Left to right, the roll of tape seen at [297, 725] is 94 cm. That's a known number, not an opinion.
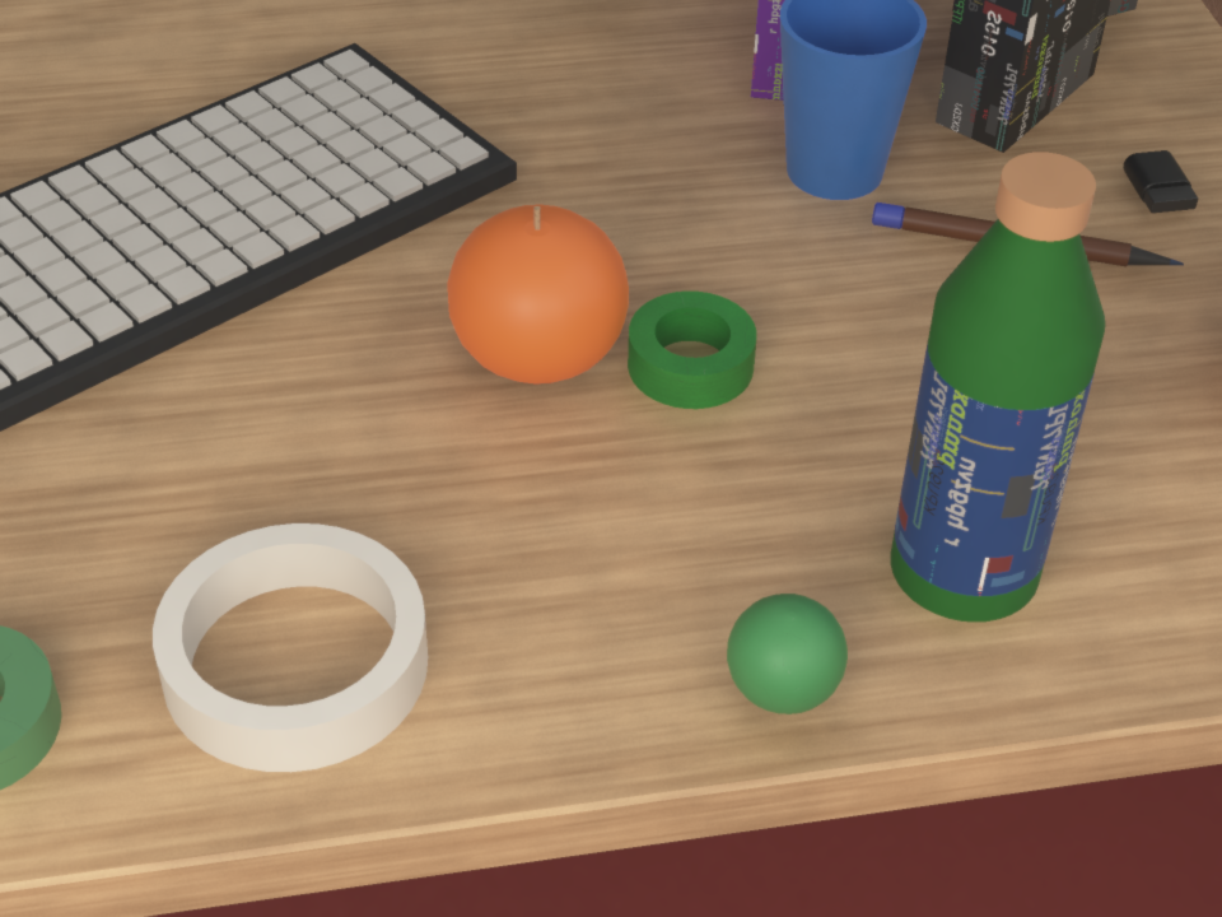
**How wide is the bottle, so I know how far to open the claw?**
Approximately 56 millimeters.

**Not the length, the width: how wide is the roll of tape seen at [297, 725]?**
It looks closer to 94 millimeters, so I'd double-check that 94 cm.

